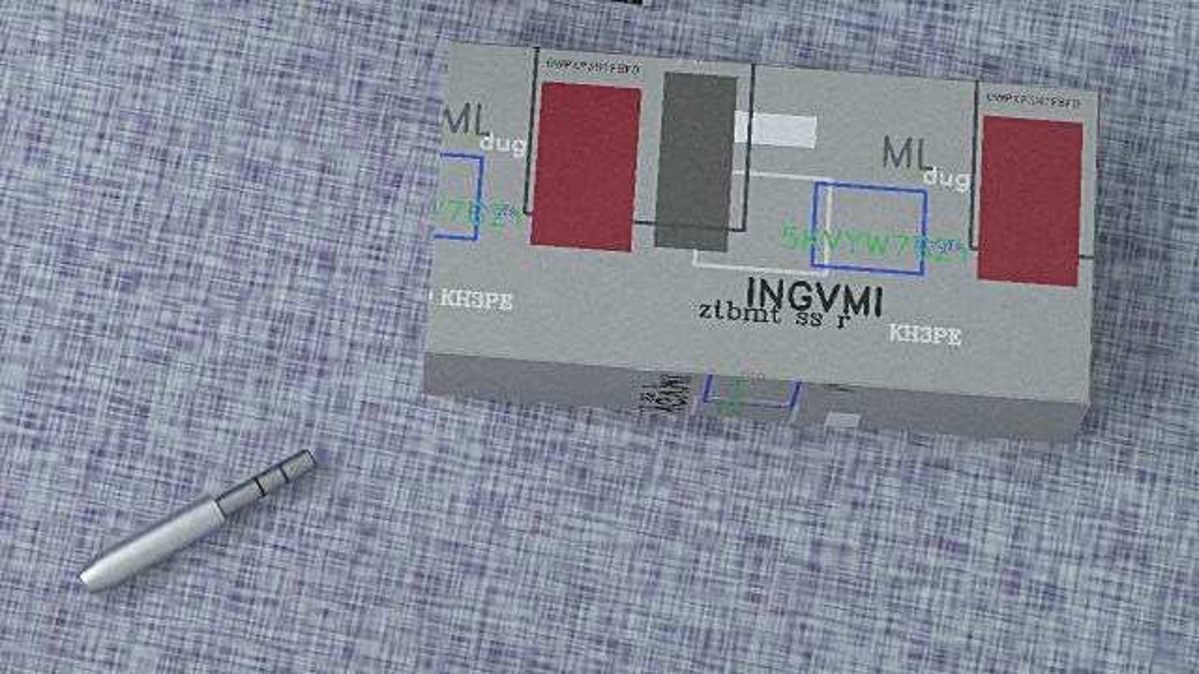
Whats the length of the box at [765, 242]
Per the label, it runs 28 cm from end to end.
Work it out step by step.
Actual size ~ 28.0 cm (your figure)
So the length is 28.0 cm.
